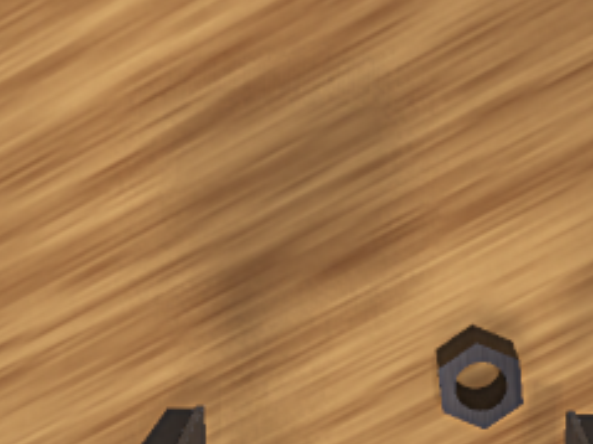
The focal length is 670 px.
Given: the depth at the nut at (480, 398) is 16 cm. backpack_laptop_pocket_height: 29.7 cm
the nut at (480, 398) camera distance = 16 cm
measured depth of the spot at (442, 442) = 17 cm
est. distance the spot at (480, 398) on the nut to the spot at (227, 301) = 6.4 cm
